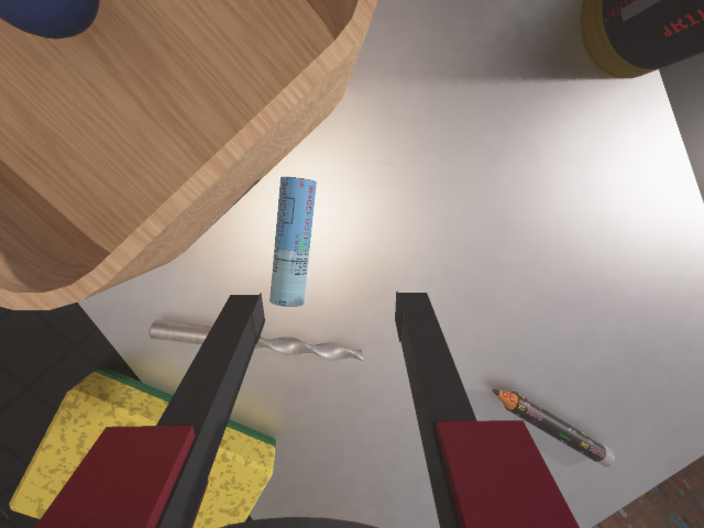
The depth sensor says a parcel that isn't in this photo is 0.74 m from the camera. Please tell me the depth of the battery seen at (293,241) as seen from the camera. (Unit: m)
0.176 m
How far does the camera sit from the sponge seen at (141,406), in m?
0.179 m
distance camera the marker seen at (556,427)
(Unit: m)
0.223 m
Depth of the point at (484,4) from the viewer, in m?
0.188 m
